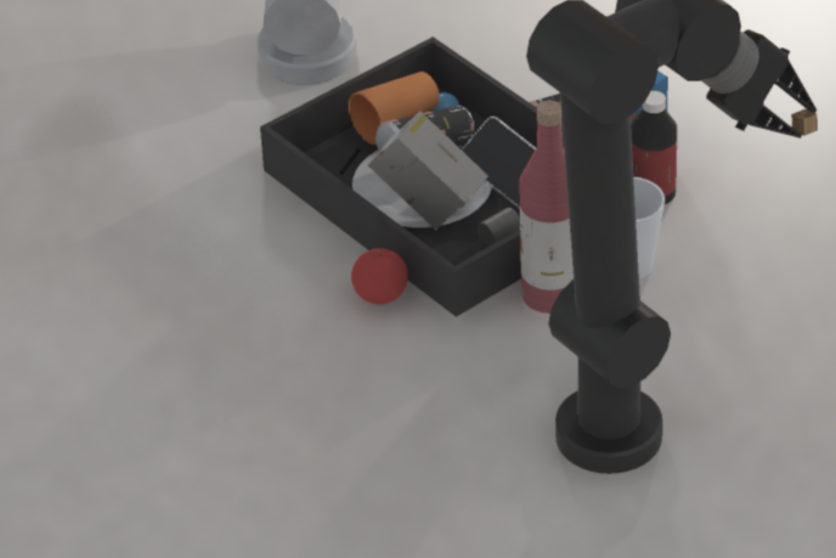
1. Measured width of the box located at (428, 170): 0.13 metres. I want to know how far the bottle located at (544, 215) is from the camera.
3.9 metres
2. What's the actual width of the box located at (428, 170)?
0.13 metres
